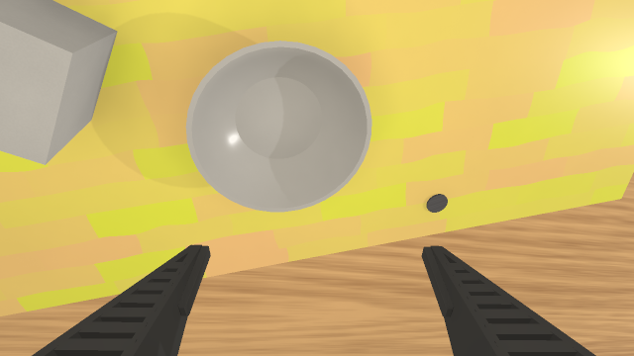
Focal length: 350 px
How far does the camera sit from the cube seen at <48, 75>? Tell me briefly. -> Around 14.4 centimetres.
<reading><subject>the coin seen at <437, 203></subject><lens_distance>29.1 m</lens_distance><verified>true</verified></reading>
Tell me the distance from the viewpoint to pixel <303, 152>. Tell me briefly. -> Approximately 24.2 centimetres.
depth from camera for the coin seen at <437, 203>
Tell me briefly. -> 29.1 m can't be right. It looks like about 29.1 centimetres.
